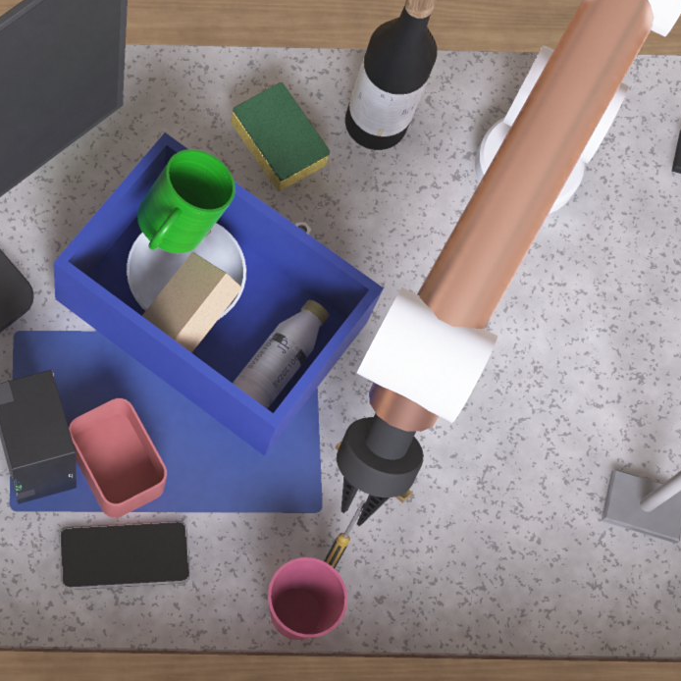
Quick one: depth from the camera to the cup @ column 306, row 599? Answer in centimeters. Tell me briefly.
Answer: The depth at the cup @ column 306, row 599 is 186 cm.
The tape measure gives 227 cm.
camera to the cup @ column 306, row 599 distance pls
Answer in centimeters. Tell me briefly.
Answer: The depth at the cup @ column 306, row 599 is 227 cm.
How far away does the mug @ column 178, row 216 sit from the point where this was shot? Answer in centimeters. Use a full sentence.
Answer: In camera coordinates, the mug @ column 178, row 216 has a depth of 222 cm.
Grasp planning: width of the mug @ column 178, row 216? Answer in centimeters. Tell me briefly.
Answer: For the mug @ column 178, row 216, the width is 9 cm.
